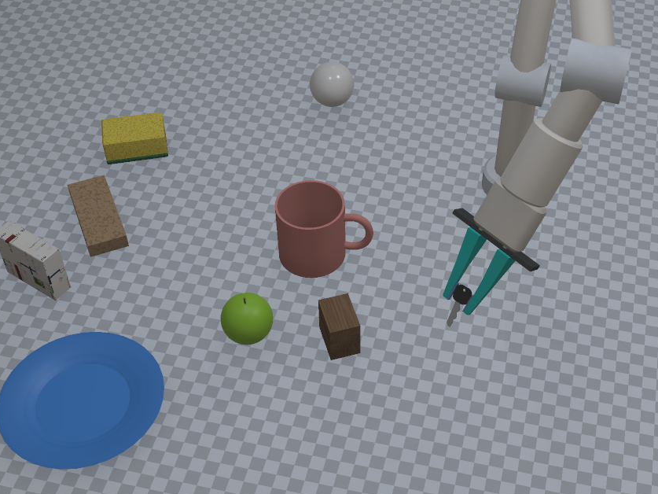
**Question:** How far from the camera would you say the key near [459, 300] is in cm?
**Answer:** It's about 112.7 centimeters away.

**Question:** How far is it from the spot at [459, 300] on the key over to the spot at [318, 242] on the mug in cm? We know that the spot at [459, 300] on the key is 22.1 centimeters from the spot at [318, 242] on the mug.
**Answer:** It comes to 22.1 centimeters.

